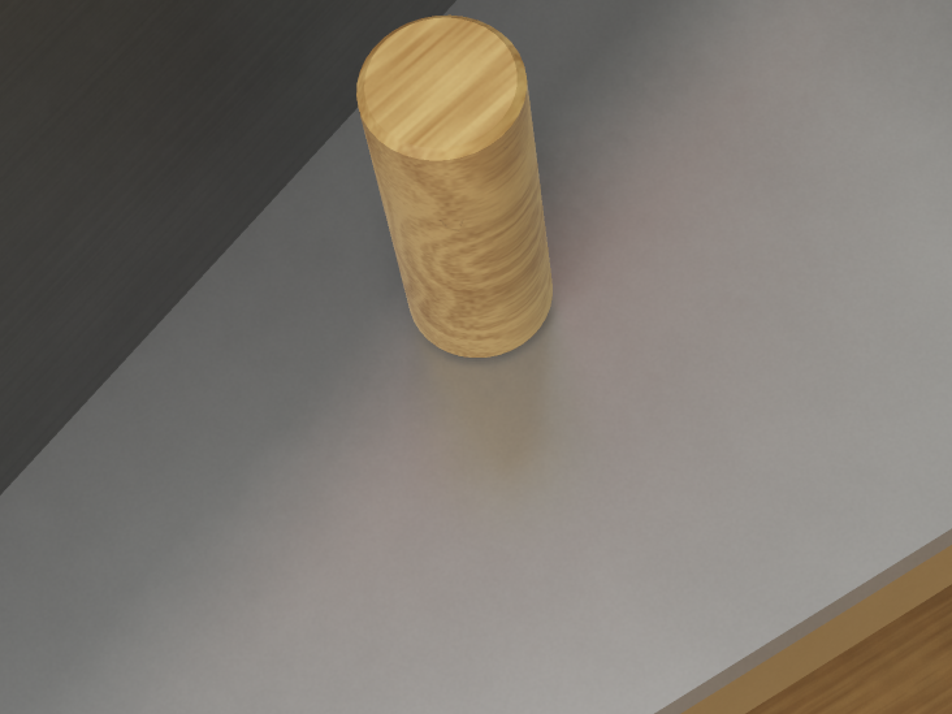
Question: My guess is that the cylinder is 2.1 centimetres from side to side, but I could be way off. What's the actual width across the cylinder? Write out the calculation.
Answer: Depth ~ 37.9 cm
Endpoints: (382, 202), (537, 171)
Span in pixels = sqrt((537 - 382)**2 + (202 - 171)**2) = 158 px
Focal length ~ 2230 px
True span = depth * span in pixels / focal length = 37.9 * 158 / 2230 = 2.7 cm
